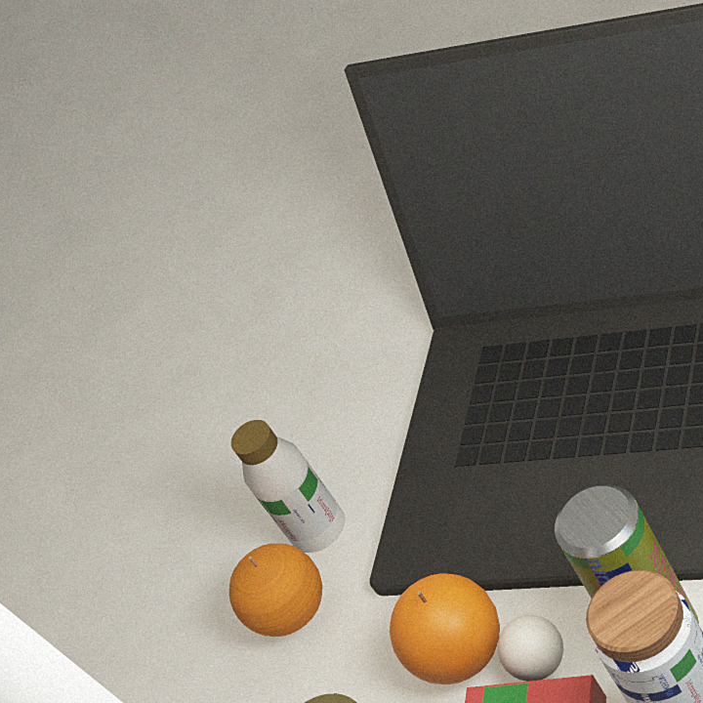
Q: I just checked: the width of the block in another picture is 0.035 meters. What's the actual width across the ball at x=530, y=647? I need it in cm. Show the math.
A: Distance ≈ 127.6 cm
Endpoints: (498, 648), (562, 648)
Size in pixels = 562 - 498 = 64 px
Focal length ≈ 1990 px
Actual size = distance * size in pixels / focal length = 127.6 * 64 / 1990 = 4.1 cm
